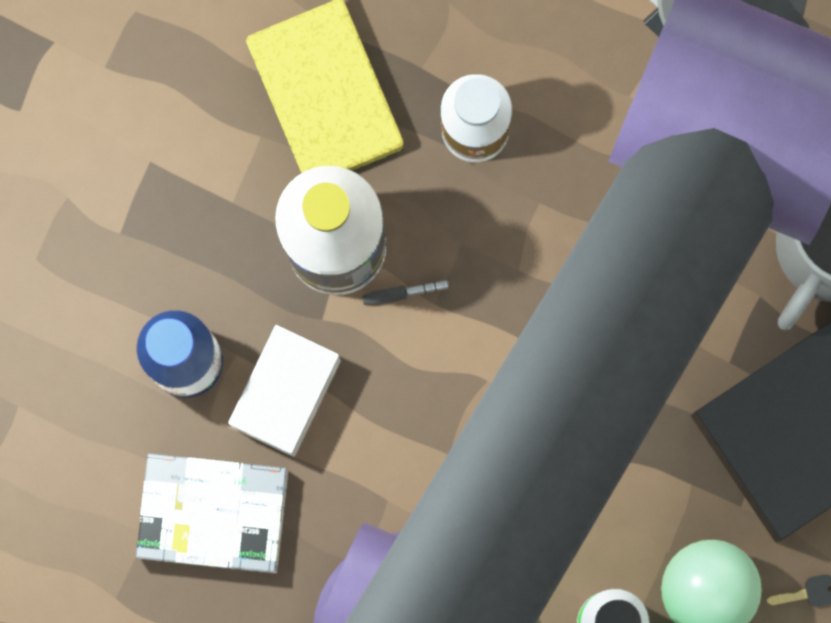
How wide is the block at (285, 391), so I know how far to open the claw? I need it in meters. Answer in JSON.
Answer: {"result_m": 0.05}
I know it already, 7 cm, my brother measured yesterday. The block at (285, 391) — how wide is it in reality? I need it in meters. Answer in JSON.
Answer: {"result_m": 0.07}
